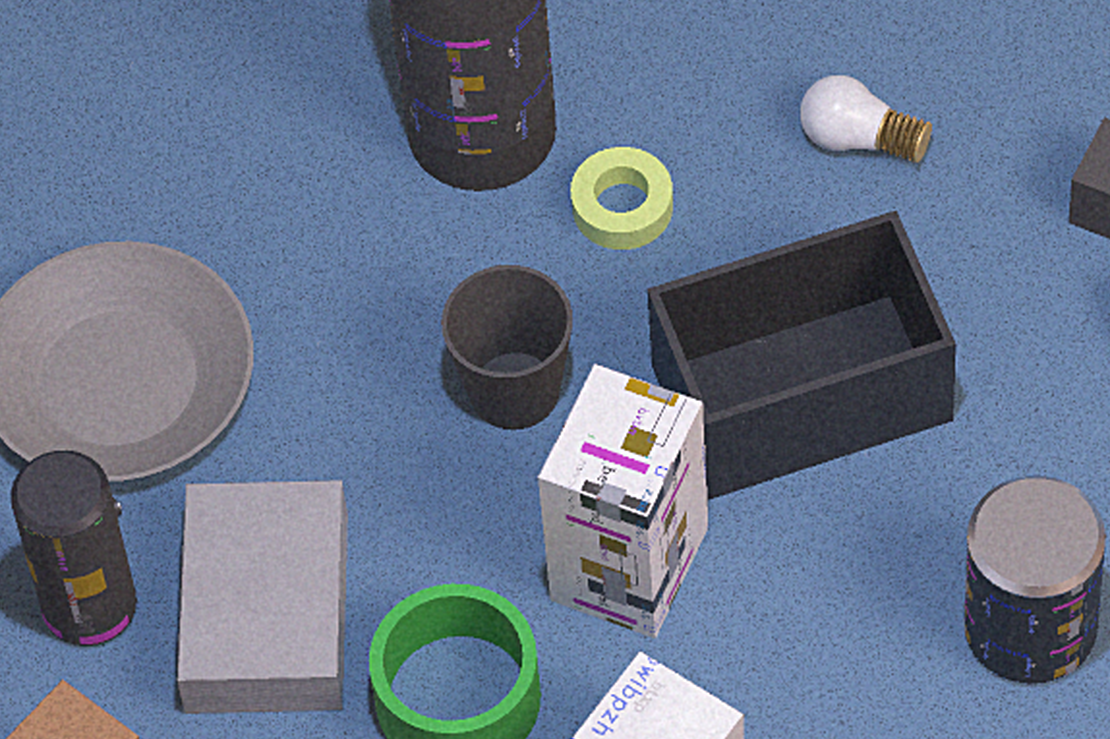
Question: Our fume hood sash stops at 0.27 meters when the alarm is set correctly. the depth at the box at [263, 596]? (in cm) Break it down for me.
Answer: Real size ≈ 8.9 cm
Opposite edges: (182, 596), (345, 596)
Size in the image = 345 − 182 = 163 px
Focal length ≈ 5180 px
Distance = focal length × real size ÷ size in the image = 5180 × 8.9 ÷ 163 = 282.8 cm
